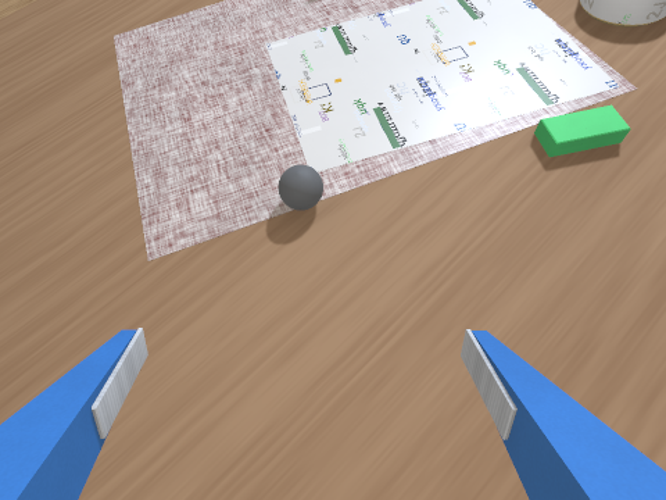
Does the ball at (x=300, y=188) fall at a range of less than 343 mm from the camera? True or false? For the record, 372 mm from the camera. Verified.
false
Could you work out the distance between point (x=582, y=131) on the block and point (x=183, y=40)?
about 506 mm
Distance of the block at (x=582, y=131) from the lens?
about 407 mm
